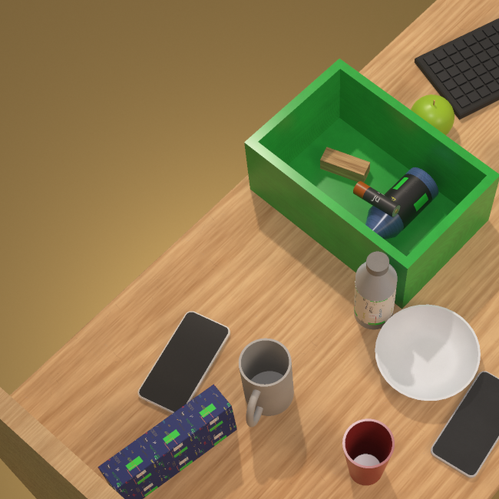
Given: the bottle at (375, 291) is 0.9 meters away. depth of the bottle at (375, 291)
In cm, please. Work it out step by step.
Distance = 90.0 cm (your figure)
No estimate is needed, so the answer is 90.0 cm.
